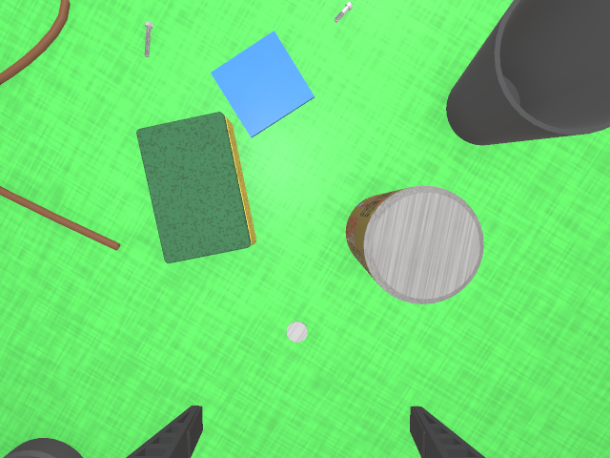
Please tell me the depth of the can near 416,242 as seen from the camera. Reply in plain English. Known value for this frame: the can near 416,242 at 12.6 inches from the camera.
You said it's 12.6 inches.
